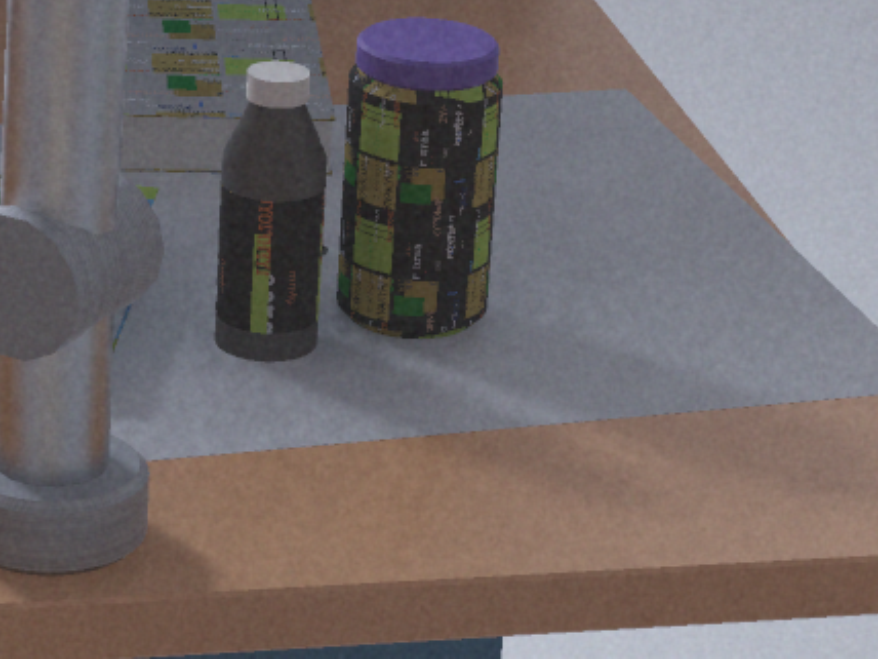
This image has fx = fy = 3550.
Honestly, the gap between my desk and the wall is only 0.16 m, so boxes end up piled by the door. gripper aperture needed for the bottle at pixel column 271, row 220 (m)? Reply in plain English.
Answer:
The width across the bottle at pixel column 271, row 220 works out to 0.05 m.
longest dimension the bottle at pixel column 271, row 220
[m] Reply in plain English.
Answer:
The true length of the bottle at pixel column 271, row 220, not its pixel size, is 0.15 m.
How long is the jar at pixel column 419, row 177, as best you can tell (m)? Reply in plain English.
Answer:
The overall length of the jar at pixel column 419, row 177 works out to 0.16 m.
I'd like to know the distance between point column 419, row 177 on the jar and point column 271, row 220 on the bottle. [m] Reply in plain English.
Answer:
As the crow flies, point column 419, row 177 on the jar to point column 271, row 220 on the bottle is 0.08 m.
